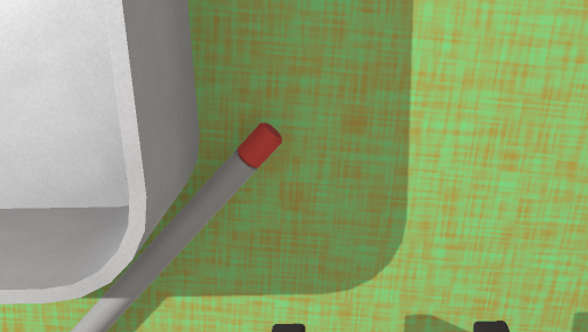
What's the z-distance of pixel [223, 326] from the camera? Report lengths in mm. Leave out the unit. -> 195
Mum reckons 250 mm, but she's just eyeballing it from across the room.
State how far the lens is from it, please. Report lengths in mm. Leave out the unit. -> 195
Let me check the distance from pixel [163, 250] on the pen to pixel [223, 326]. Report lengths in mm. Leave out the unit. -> 36
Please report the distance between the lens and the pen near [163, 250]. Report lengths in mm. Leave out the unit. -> 178
